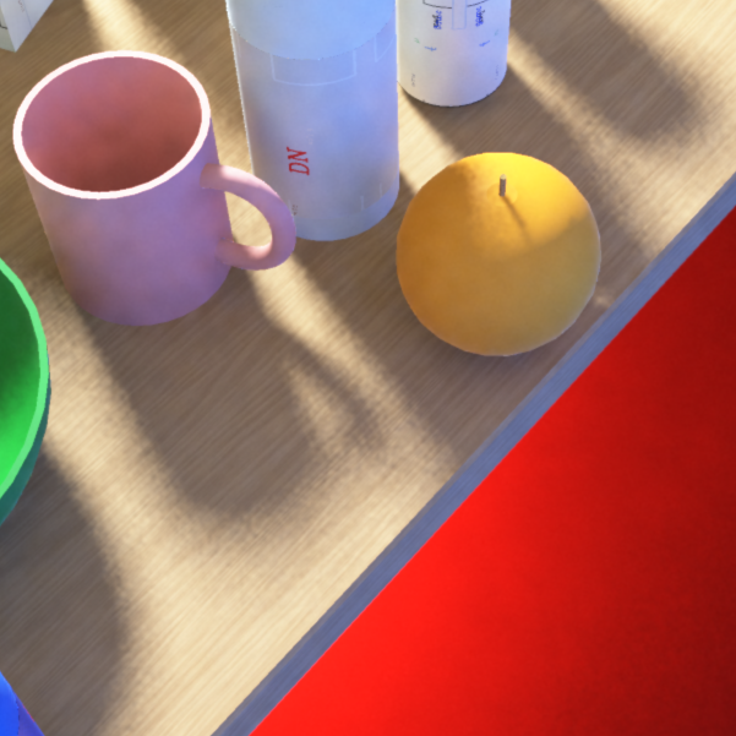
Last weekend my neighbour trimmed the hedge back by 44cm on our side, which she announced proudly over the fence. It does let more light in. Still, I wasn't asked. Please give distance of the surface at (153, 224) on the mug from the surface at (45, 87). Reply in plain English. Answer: The surface at (153, 224) on the mug and the surface at (45, 87) are 7.4cm apart.
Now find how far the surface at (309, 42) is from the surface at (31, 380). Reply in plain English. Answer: From the surface at (31, 380) to the surface at (309, 42) it is 16.9cm.
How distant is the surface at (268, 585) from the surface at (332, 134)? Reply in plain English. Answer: In the real scene, the surface at (332, 134) and the surface at (268, 585) are separated by 18.1cm, point to point.
